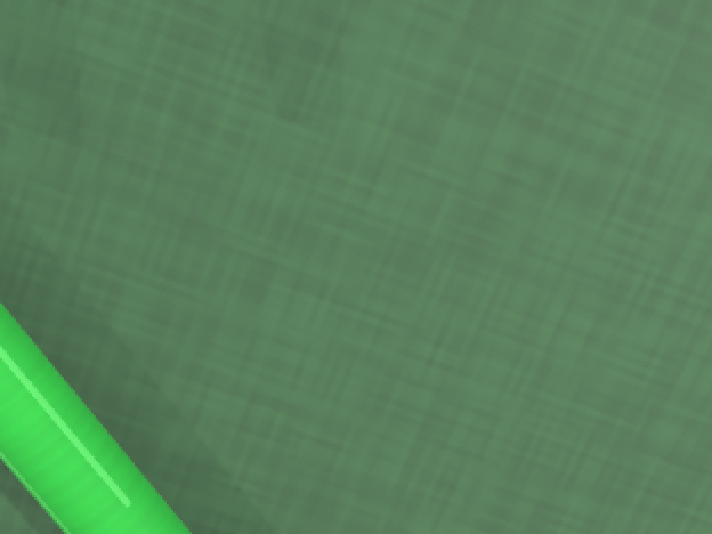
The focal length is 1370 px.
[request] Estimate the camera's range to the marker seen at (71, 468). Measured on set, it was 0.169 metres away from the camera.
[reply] 0.169 metres
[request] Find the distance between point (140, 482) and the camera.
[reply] about 0.175 metres
